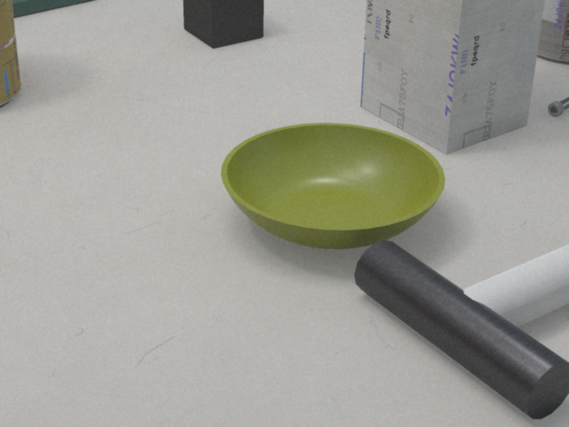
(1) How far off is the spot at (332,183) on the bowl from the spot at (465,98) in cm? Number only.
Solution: 9.6
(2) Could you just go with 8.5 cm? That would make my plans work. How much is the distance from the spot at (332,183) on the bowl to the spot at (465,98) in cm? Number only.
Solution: 9.6
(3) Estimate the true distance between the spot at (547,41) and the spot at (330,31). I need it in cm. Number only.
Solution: 15.5
